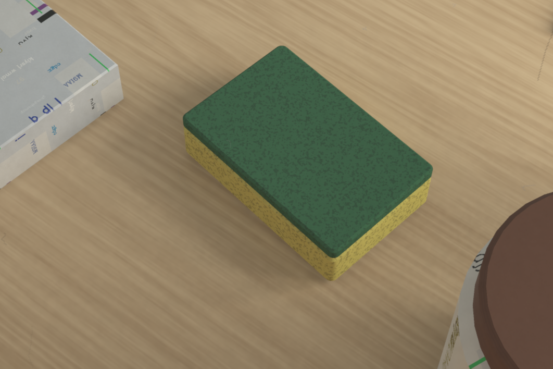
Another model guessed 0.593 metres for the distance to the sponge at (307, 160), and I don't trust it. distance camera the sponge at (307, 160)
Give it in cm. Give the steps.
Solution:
Actual size ≈ 9.3 cm
Endpoints: (226, 83), (389, 232)
Apparent size = √((389 - 226)² + (232 - 83)²) = 221 px
Focal length ≈ 1130 px
Distance from the camera = focal length · actual size / apparent size = 1130 · 9.3 / 221 = 47.6 cm
